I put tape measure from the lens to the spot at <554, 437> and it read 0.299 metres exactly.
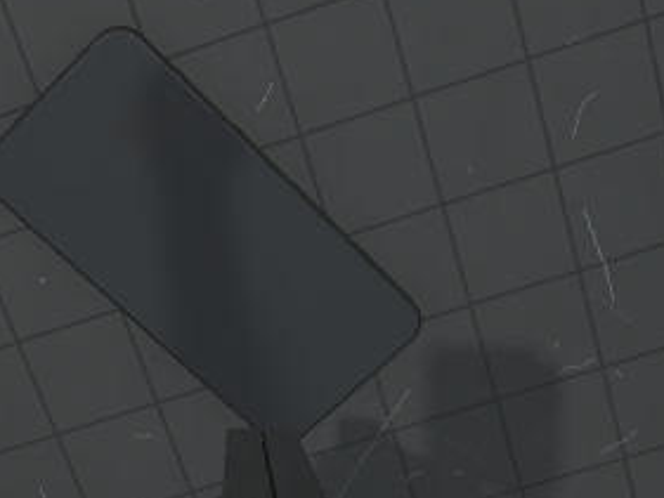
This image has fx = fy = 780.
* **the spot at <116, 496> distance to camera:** 0.274 metres.
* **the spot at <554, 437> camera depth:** 0.299 metres.
